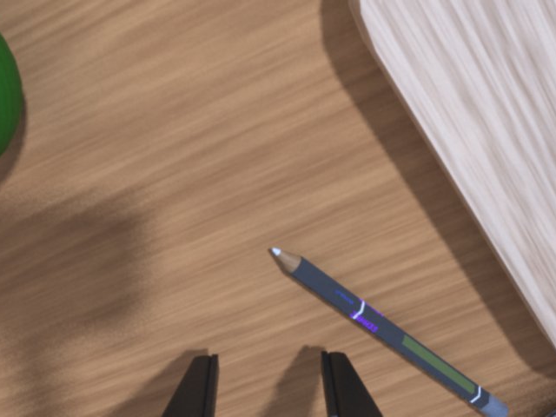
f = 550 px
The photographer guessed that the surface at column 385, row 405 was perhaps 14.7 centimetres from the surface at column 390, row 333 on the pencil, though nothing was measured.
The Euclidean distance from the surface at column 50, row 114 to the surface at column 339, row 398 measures 11.7 centimetres.
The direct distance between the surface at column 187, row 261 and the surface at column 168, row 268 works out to 0.7 centimetres.
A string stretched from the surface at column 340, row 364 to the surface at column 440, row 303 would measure 4.3 centimetres.
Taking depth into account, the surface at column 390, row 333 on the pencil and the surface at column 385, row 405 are 4.1 centimetres apart.
